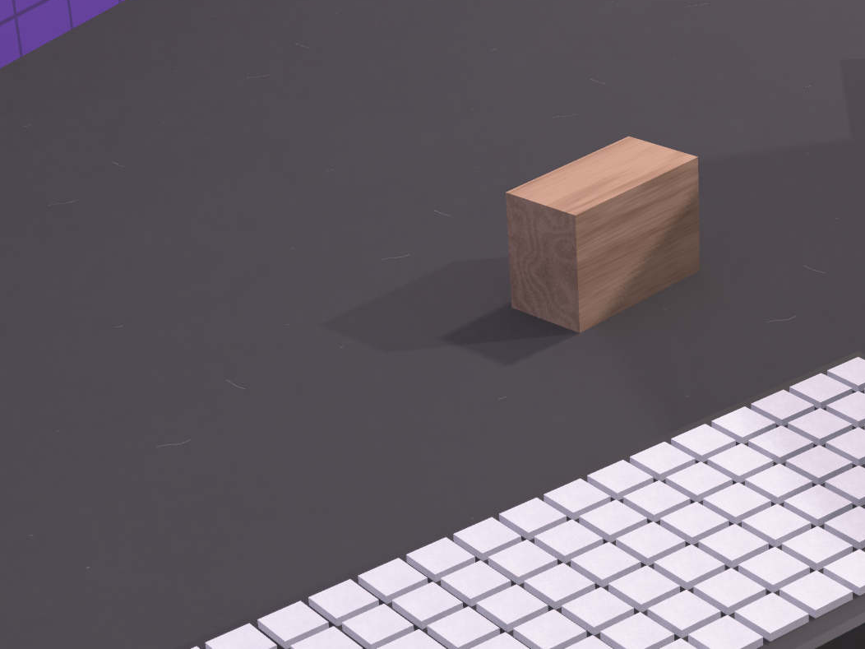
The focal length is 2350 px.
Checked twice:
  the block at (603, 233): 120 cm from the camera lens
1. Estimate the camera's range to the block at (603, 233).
120 cm
